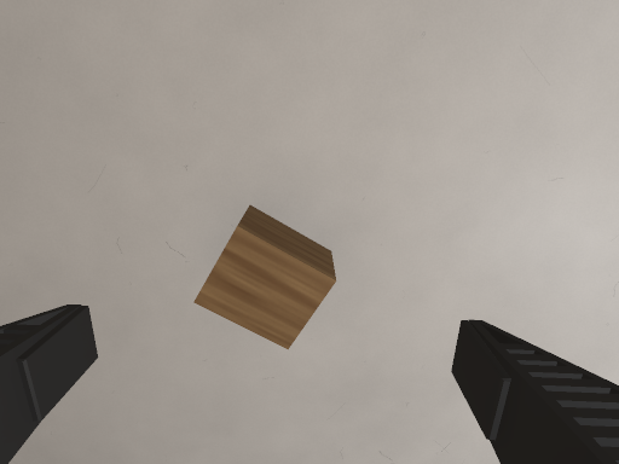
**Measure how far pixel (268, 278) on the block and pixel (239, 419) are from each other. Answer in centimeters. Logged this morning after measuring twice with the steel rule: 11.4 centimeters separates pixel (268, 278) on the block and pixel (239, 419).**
11.4 centimeters

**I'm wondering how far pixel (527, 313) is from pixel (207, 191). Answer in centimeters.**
approx. 17.2 centimeters

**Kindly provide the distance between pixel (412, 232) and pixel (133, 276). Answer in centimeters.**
approx. 13.8 centimeters

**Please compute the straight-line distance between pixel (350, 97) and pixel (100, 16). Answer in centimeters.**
approx. 10.3 centimeters

